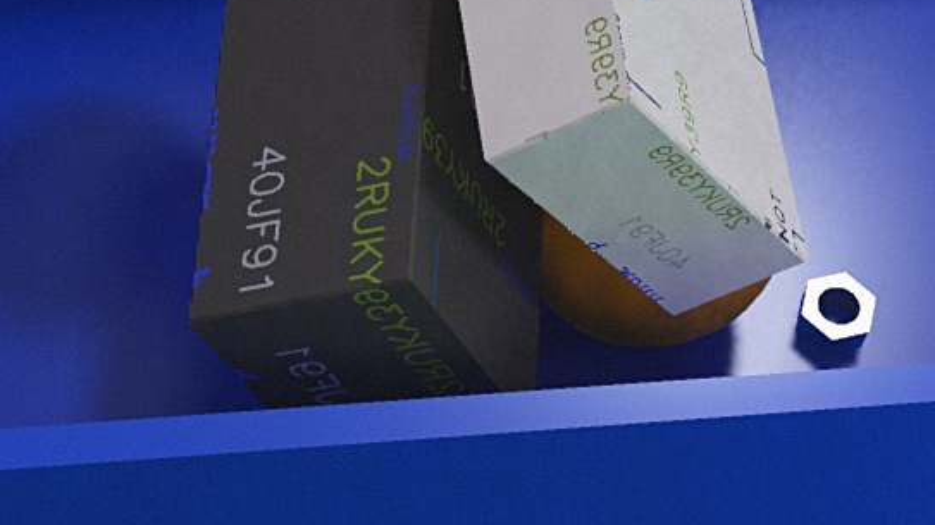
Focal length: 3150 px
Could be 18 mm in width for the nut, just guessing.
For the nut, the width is 20 mm.
